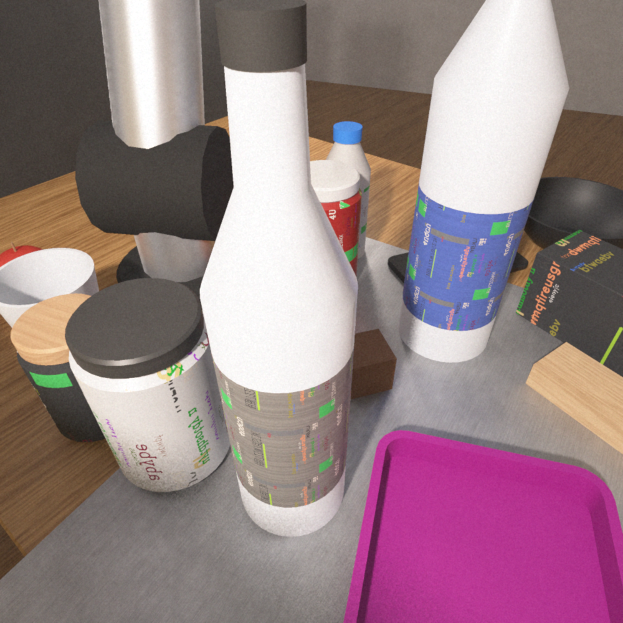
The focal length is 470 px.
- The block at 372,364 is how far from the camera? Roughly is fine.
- approximately 0.39 meters
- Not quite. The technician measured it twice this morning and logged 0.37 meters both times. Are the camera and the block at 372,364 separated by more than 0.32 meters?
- yes
